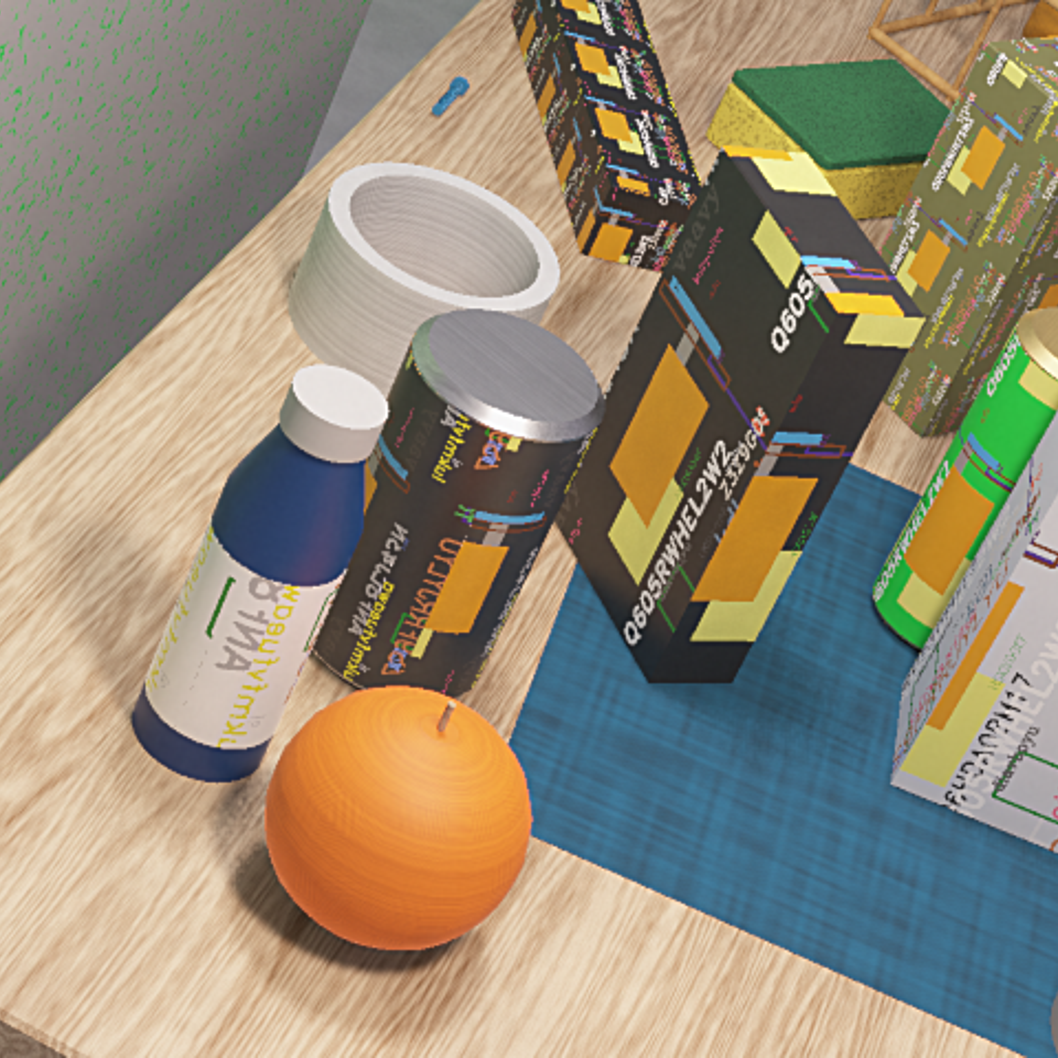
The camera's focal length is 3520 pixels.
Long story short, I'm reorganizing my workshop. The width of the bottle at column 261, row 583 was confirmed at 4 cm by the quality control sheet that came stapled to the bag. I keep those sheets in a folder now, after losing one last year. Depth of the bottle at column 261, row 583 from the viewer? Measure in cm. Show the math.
Physical span: about 4.0 cm (from the question)
Edges: (198, 544), (332, 601)
Span in the image = sqrt((332 - 198)^2 + (601 - 544)^2) = 146 px
Depth = focal length * physical span / span in the image = 3520 * 4.0 / 146 = 96.4 cm
